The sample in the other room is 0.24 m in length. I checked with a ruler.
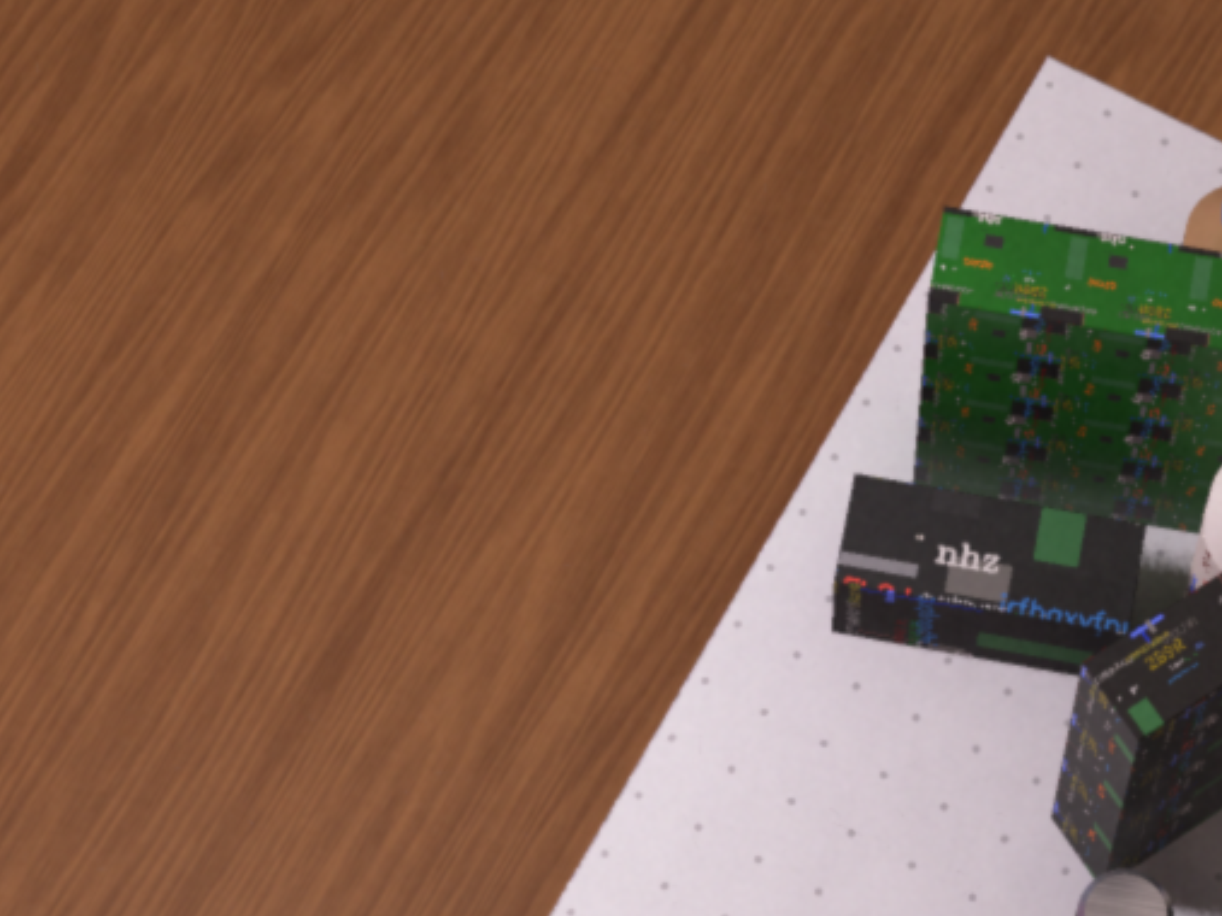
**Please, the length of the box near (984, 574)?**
approximately 0.17 m

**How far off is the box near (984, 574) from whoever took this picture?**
approximately 2.71 m

